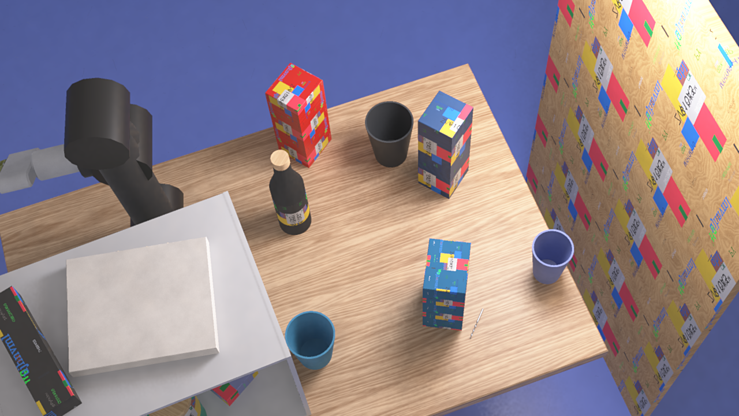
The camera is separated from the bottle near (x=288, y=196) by 1.74 m.
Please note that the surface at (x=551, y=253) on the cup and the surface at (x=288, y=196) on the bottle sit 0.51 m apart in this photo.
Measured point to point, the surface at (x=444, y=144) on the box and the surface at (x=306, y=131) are 0.28 m apart.
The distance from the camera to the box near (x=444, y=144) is 1.87 m.
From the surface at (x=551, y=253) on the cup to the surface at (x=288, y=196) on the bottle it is 0.51 m.
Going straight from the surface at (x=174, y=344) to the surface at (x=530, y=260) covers 0.74 m.
